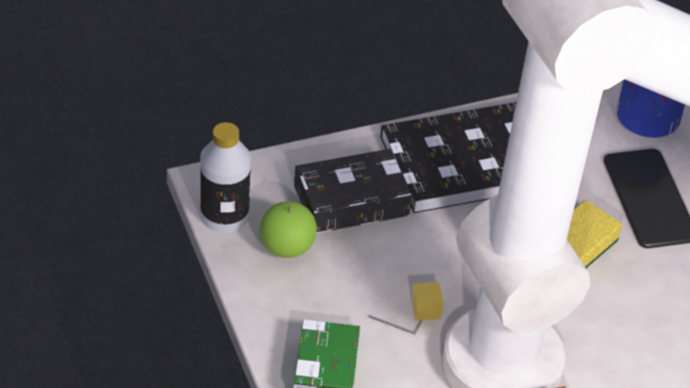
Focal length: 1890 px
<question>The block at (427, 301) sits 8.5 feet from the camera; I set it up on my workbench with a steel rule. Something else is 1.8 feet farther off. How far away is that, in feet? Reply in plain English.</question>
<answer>Going by the figure you gave, it's 10.3 feet.</answer>
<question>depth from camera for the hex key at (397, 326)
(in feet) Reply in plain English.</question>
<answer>It's 8.5 feet away.</answer>
